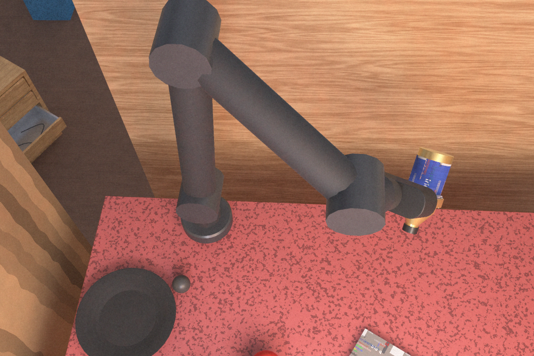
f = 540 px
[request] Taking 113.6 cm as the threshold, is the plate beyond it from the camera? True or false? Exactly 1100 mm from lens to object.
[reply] false
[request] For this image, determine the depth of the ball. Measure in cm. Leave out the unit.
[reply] 109.5
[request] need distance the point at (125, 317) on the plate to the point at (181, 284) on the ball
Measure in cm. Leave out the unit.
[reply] 13.3
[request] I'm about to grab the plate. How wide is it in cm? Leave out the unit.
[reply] 20.2
